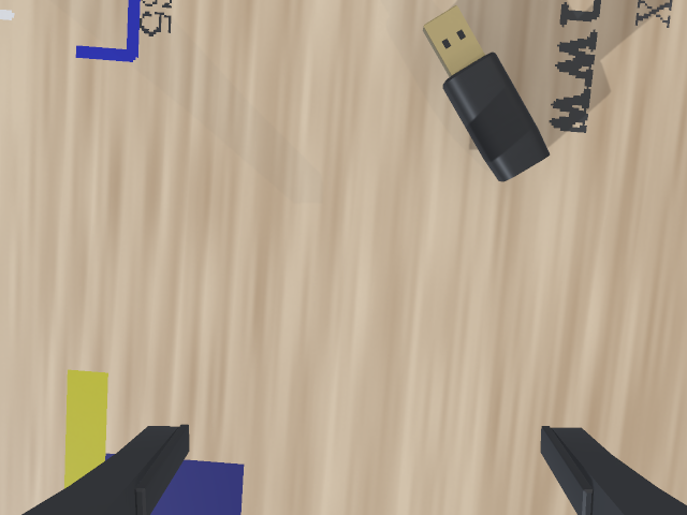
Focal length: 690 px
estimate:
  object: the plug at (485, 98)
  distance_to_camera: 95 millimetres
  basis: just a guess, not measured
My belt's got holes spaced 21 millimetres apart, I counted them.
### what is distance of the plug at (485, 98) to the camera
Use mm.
140 millimetres

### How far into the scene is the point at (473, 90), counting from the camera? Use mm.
140 millimetres

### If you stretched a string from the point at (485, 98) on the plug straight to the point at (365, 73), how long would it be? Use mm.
29 millimetres

